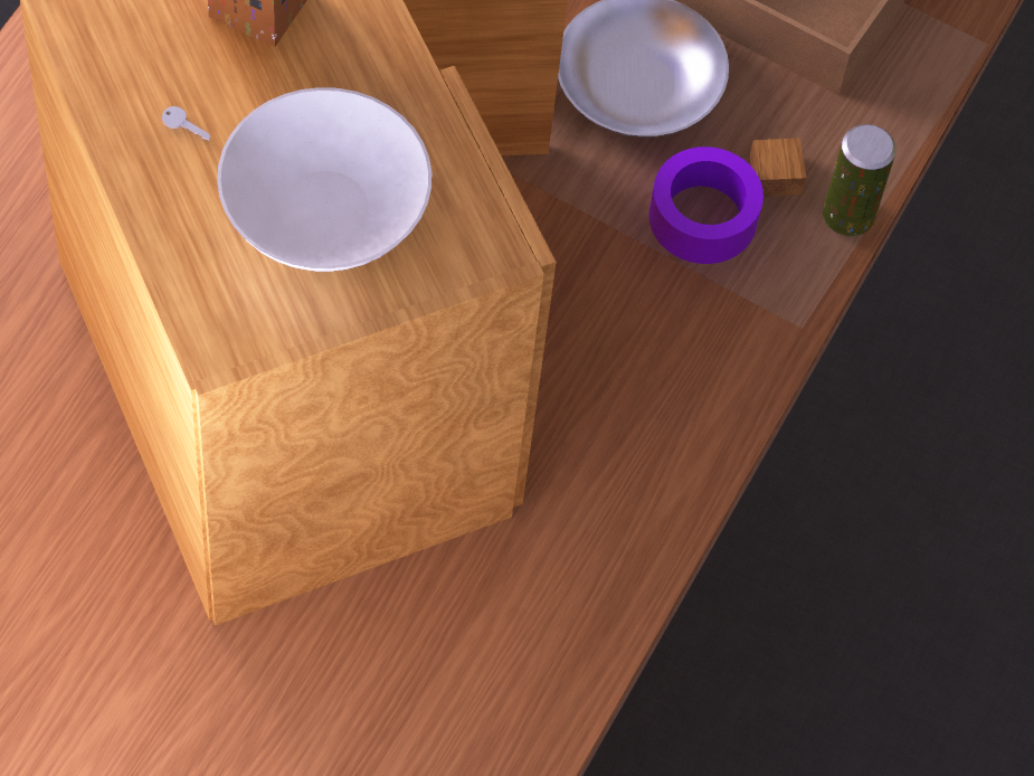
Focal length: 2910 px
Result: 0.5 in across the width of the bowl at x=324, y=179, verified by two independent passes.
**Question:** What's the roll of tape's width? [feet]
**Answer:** roughly 0.4 ft

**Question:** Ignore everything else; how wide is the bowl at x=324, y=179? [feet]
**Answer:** That 0.5 in doesn't fit this picture. I'd estimate 0.5 ft.

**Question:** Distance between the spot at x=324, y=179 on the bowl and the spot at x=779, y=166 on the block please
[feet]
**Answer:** roughly 2.3 ft

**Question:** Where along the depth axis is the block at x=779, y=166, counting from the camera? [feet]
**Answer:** roughly 9.7 ft

